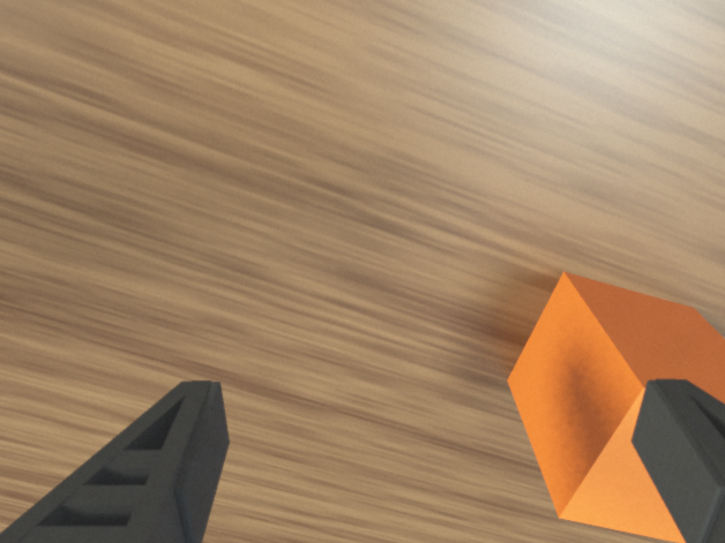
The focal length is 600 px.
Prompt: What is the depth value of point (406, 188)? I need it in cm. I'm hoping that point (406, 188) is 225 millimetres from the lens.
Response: 16.6cm

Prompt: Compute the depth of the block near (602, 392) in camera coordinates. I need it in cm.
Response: 14.5cm

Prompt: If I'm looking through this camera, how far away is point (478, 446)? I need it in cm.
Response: 21.2cm

